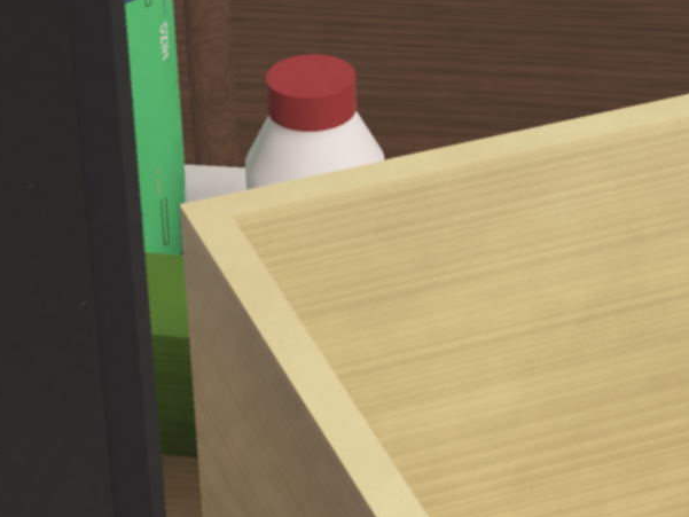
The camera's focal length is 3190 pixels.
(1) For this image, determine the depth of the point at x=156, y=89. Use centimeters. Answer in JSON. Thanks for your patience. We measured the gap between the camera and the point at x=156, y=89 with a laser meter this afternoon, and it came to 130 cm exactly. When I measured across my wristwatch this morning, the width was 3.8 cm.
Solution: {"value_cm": 130}
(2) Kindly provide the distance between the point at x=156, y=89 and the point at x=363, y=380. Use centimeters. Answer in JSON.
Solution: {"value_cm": 27.4}
